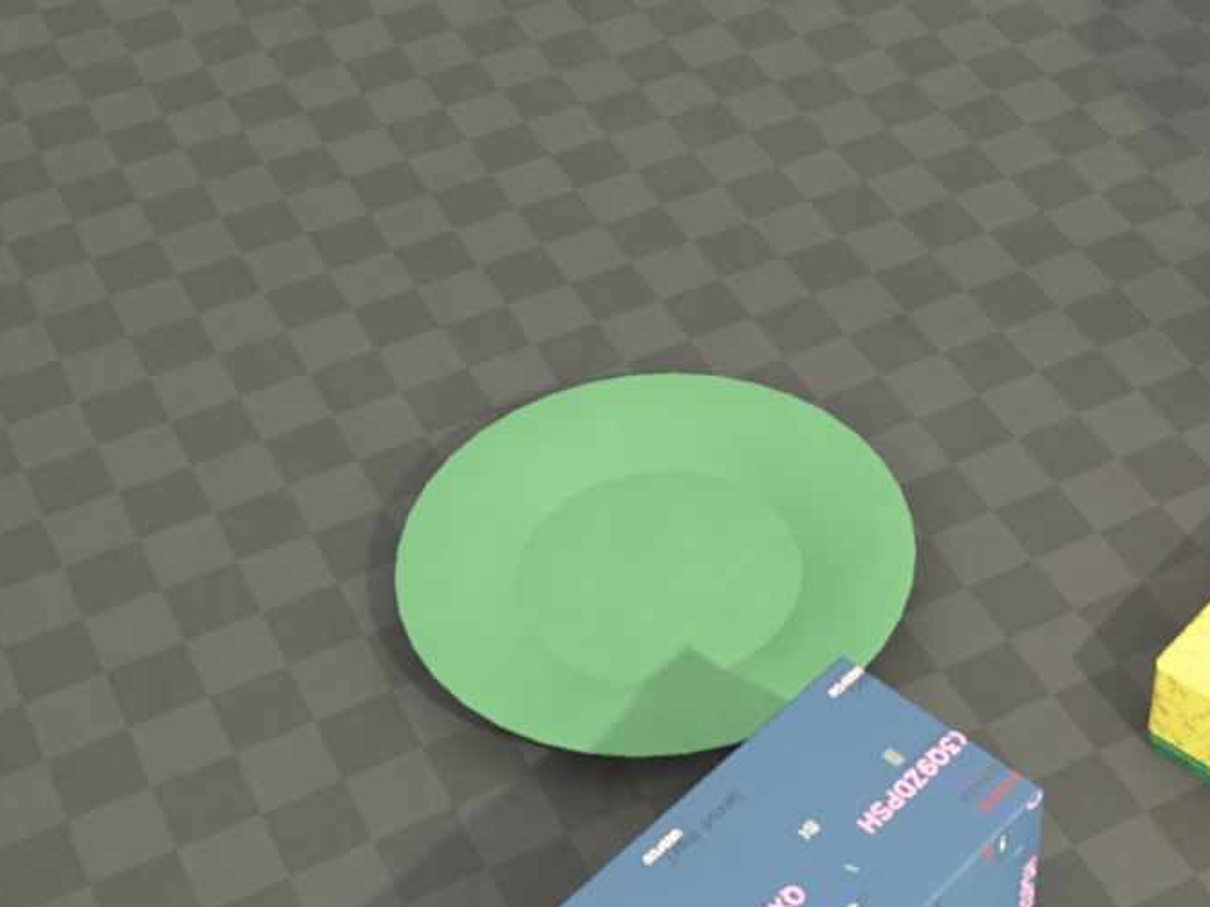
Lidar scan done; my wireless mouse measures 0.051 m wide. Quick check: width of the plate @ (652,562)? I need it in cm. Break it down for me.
Distance from the camera ~ 67.0 cm
Edge pixels: (398, 565), (912, 565)
Size in the image = 912 - 398 = 514 px
Focal length ~ 2290 px
Physical size = distance from the camera * size in the image / focal length = 67.0 * 514 / 2290 = 15.0 cm
